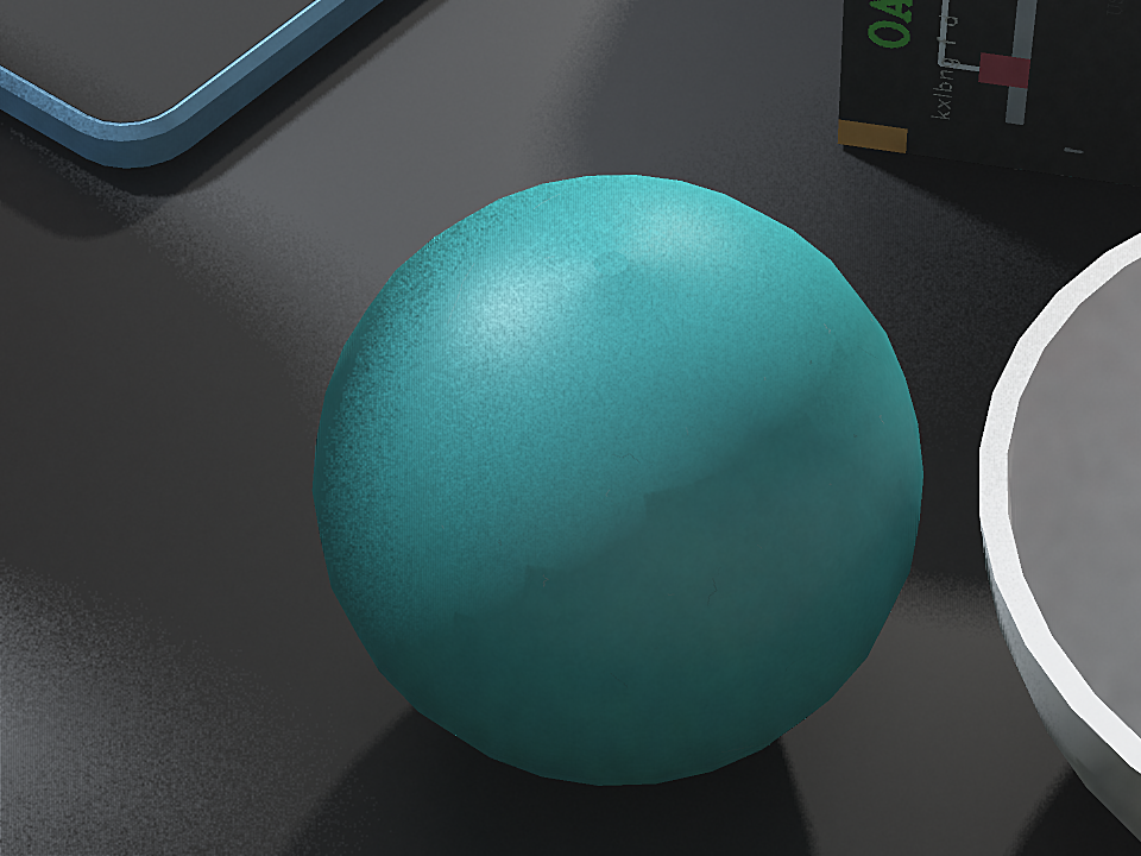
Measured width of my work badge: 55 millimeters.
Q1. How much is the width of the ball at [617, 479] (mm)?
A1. 64

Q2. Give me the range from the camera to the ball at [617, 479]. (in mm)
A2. 273

